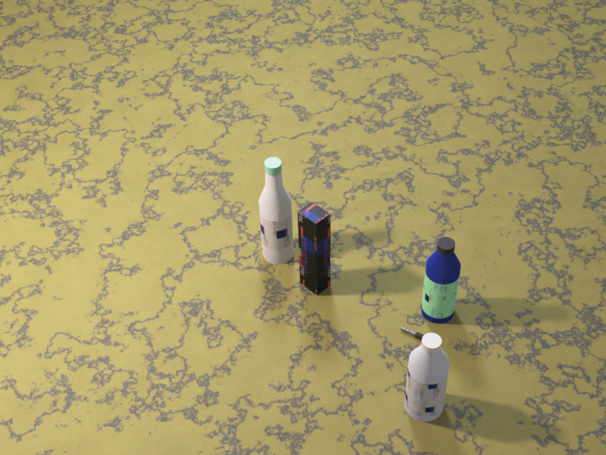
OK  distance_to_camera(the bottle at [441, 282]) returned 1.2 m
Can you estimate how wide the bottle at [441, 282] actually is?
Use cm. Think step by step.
Distance = 120.0 cm (from the question)
Edges: (424, 277), (458, 282)
Size in the image = √((458 − 424)² + (282 − 277)²) = 34 px
Focal length ≈ 920 px
Real size = distance × size in the image ÷ focal length = 120.0 × 34 ÷ 920 = 4.4 cm
